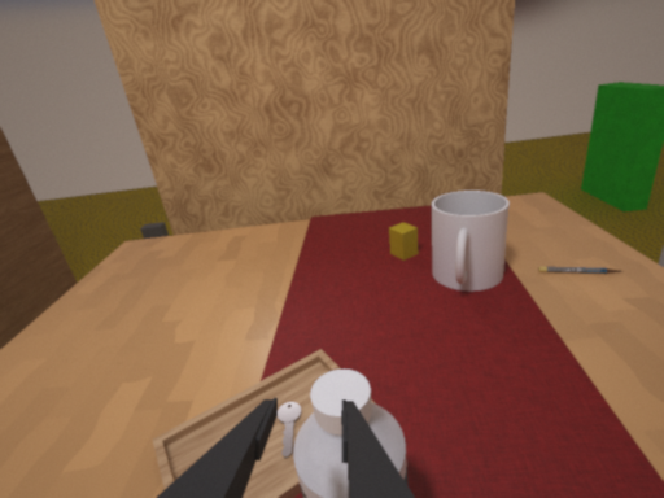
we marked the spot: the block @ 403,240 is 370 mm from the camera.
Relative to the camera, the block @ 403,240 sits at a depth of 370 mm.
